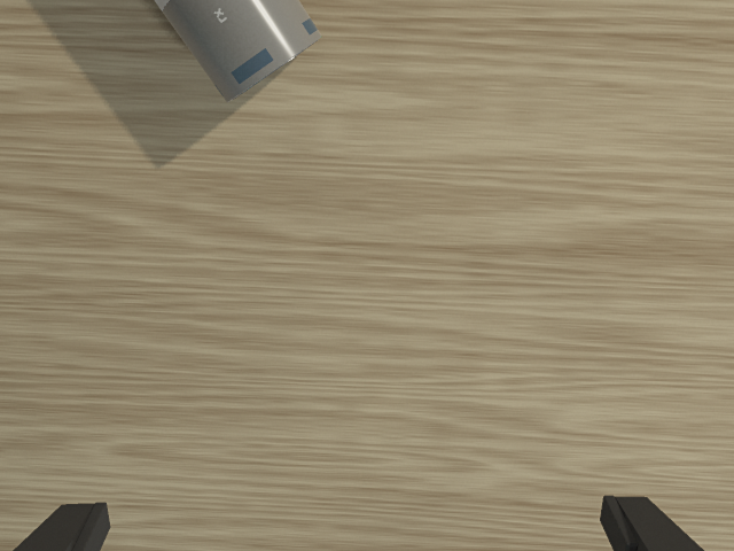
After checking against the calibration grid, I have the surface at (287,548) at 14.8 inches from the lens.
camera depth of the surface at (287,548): 14.8 inches.
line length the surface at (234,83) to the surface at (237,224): 3 inches.
